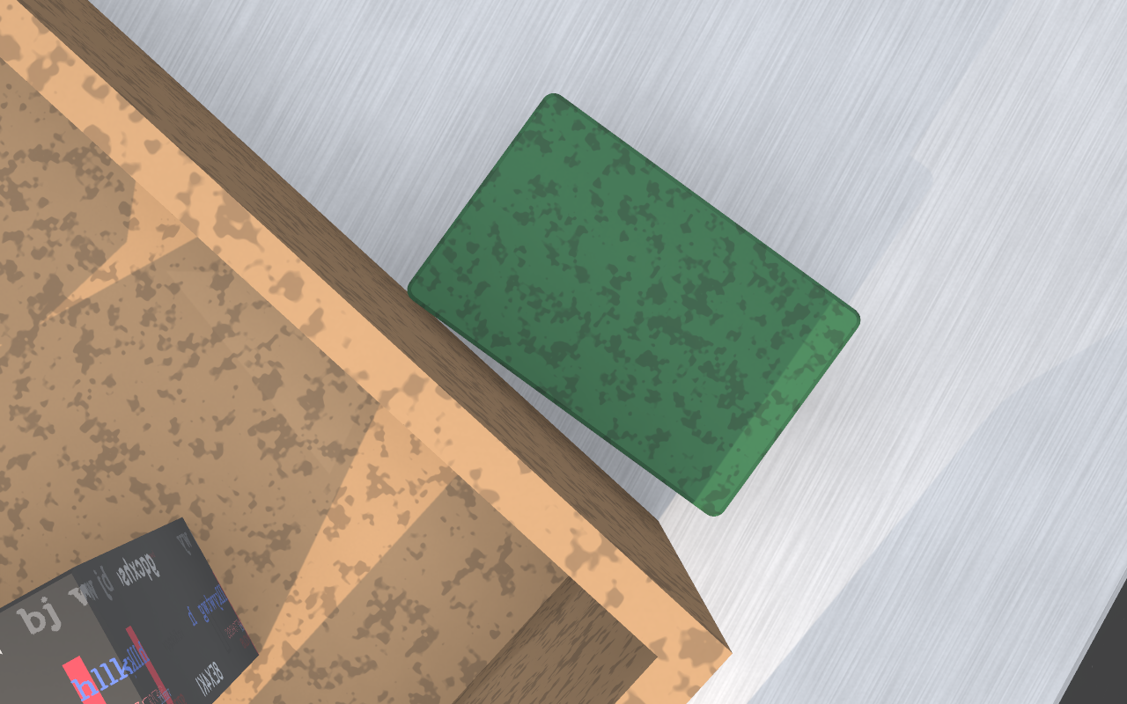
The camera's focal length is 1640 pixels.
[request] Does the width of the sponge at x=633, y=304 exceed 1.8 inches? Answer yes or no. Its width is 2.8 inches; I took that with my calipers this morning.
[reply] yes
